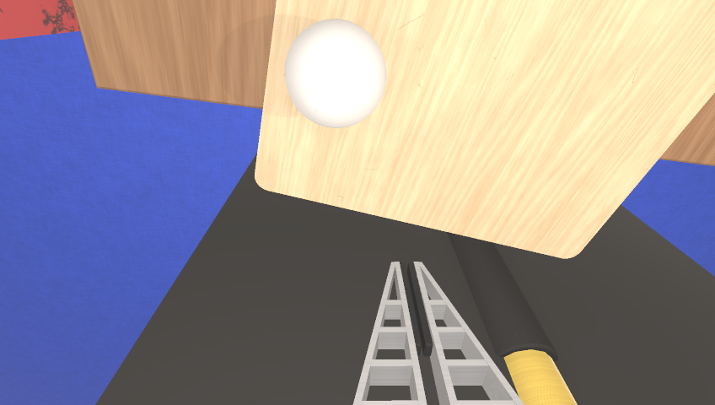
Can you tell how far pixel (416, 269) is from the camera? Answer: approximately 124mm
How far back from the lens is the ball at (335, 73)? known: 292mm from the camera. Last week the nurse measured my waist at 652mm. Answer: 292mm
